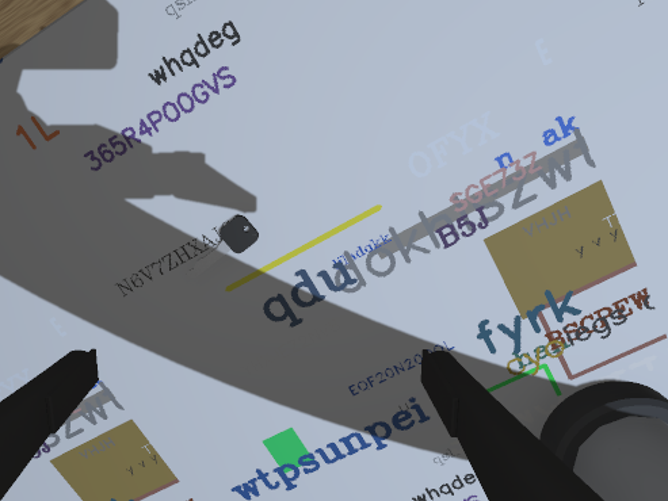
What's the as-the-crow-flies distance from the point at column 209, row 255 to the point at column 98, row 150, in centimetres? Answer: 9
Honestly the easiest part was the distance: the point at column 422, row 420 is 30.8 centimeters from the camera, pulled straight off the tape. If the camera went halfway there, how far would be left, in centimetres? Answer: 15.4
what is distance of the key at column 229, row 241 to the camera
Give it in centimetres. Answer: 25.3
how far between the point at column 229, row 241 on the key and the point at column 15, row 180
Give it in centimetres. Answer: 13.4
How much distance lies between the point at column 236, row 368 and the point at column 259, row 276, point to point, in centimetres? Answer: 6.7
